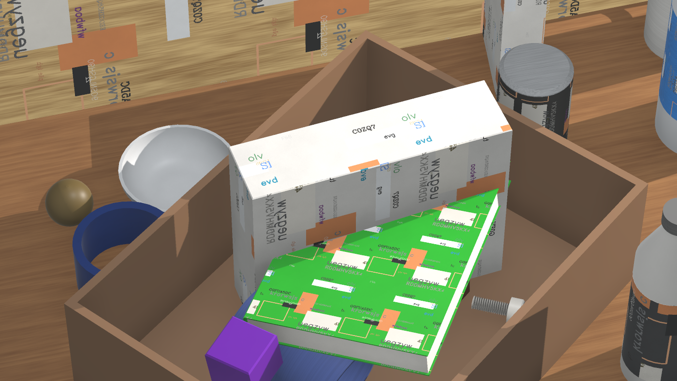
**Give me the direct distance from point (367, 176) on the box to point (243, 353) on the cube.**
0.18m

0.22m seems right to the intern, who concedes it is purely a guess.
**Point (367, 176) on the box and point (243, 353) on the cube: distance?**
0.18m

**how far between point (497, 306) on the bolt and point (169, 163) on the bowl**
0.34m

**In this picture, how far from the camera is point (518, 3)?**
2.22m

